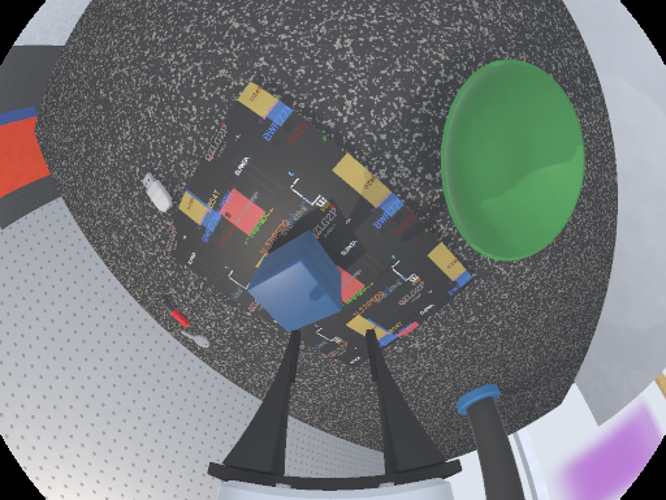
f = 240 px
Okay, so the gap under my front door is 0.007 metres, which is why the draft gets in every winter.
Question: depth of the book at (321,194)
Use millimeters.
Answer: 166 mm.

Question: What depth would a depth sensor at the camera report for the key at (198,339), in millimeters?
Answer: 262 mm.

